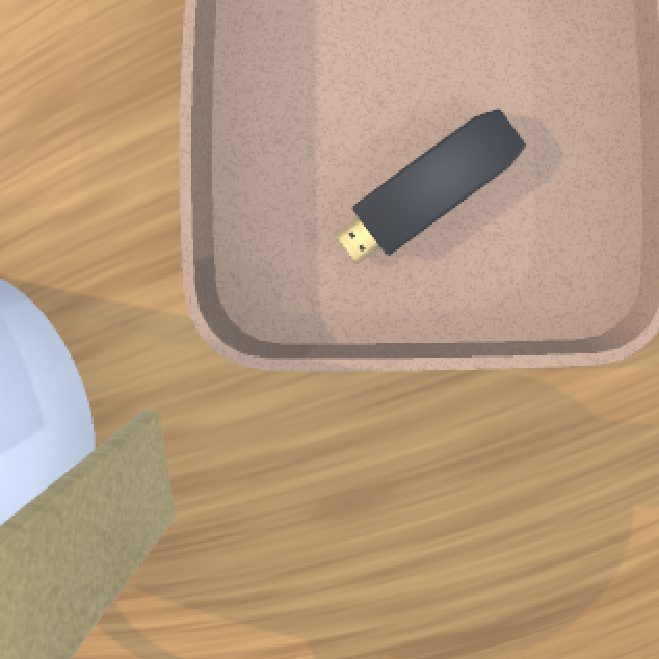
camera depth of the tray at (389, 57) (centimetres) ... 12.5
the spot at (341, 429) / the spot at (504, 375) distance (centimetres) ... 4.3
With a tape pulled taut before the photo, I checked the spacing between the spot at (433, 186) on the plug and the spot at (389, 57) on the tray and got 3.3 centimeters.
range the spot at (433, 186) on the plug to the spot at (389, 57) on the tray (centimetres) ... 3.3
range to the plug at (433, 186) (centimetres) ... 12.2
